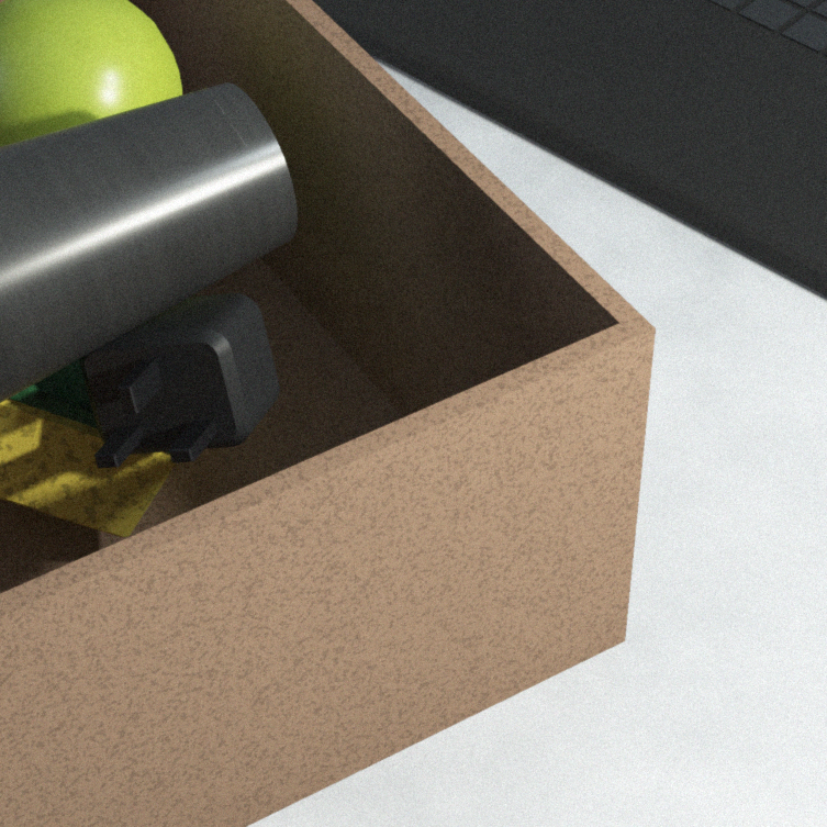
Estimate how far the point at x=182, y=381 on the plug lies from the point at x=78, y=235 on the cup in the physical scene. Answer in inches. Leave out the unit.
2.2
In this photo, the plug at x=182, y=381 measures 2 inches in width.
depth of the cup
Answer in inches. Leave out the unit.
25.5
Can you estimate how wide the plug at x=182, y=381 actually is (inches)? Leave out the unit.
2
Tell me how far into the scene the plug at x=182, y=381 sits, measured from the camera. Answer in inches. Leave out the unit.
26.9
